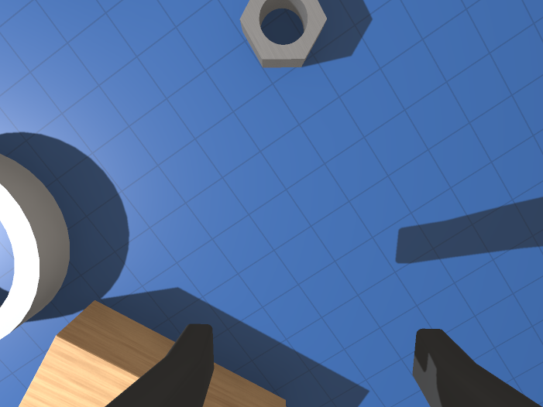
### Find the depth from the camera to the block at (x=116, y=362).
Looks like 0.154 m.

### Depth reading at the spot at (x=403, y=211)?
0.175 m.

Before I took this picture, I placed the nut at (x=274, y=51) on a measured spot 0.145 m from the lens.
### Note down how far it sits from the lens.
The camera is 0.145 m from the nut at (x=274, y=51).

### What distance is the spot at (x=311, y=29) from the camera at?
The depth is 0.144 m.

